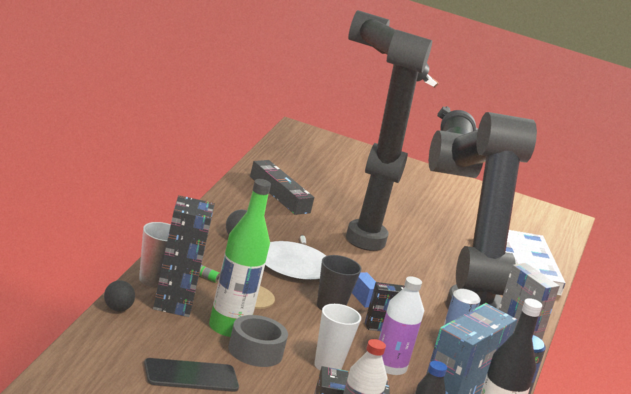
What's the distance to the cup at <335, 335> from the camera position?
2.8 metres
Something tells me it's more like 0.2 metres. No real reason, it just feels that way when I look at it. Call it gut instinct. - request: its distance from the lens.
2.8 metres
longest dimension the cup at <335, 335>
0.1 metres
